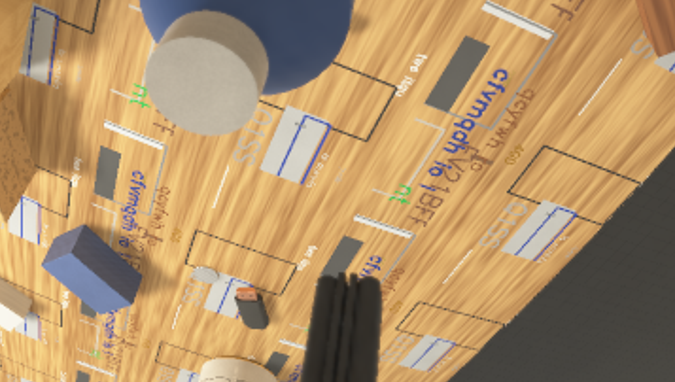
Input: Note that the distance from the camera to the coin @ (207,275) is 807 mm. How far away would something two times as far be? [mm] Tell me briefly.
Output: It works out to 1614 mm.
